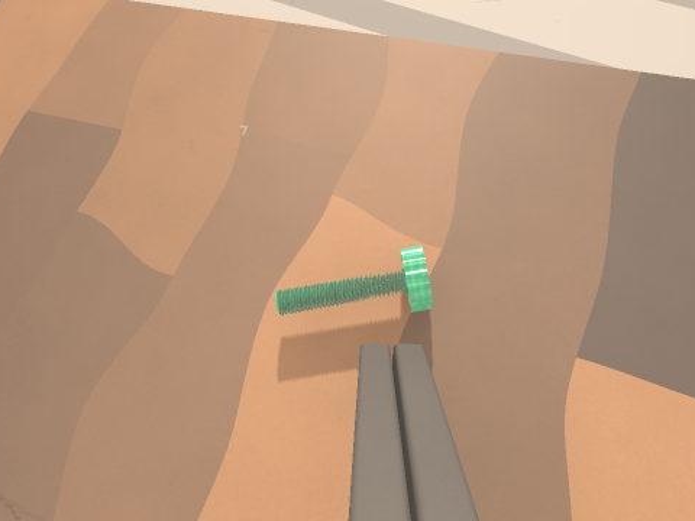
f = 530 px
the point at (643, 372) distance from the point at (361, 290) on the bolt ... 2.5 inches
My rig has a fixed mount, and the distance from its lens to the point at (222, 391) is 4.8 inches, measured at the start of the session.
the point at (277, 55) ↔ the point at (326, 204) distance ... 2.1 inches
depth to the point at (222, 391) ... 4.8 inches
